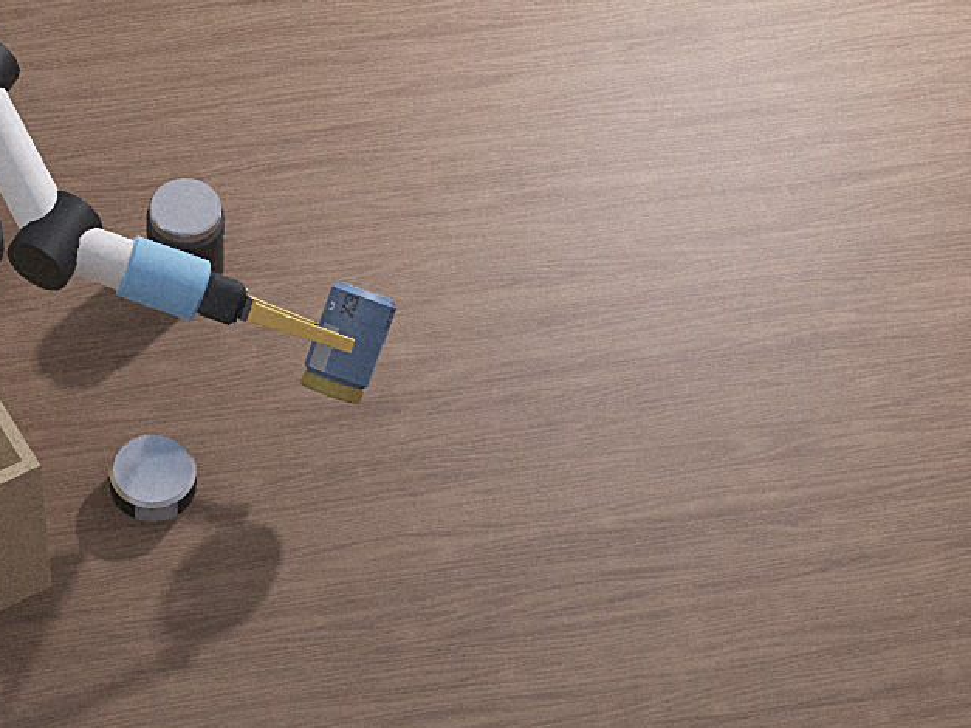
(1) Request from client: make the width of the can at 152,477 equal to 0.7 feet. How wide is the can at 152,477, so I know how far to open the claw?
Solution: 0.3 feet
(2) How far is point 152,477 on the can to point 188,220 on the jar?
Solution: 0.9 feet
